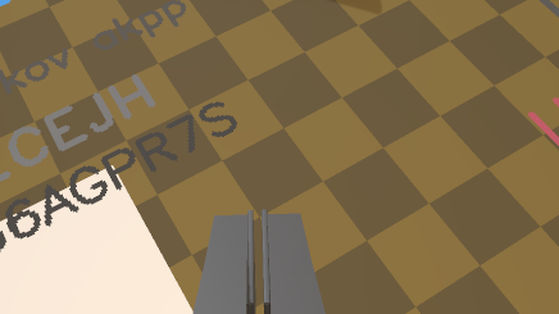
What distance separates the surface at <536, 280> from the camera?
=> 0.197m
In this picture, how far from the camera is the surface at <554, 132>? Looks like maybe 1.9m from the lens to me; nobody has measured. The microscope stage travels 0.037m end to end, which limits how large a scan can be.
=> 0.223m
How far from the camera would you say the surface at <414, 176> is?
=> 0.214m
